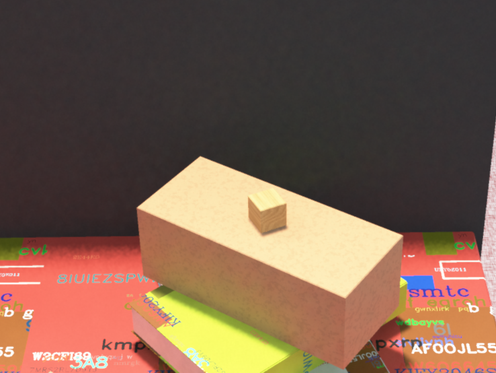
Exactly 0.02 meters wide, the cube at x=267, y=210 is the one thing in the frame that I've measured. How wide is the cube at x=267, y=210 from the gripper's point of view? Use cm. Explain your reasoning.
Actual size ≈ 2.0 cm (as stated)
Answer: 2.0 cm
